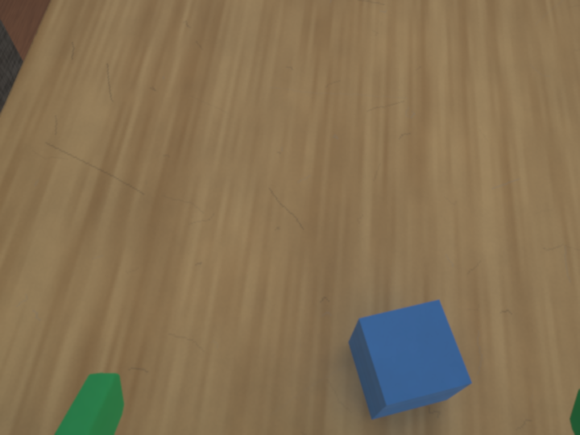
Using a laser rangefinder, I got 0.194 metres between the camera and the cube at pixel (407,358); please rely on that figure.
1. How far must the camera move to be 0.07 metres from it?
0.124 metres
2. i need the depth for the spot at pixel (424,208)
~0.258 metres
